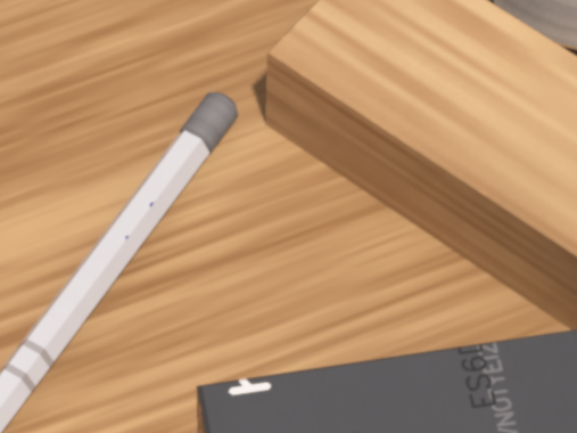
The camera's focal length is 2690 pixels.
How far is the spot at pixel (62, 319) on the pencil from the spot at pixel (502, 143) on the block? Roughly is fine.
approx. 9 cm

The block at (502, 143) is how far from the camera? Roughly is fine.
approx. 51 cm

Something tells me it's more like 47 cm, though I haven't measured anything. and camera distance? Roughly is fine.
approx. 51 cm

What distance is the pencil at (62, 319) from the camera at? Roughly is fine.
approx. 50 cm

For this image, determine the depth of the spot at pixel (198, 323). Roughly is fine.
approx. 51 cm

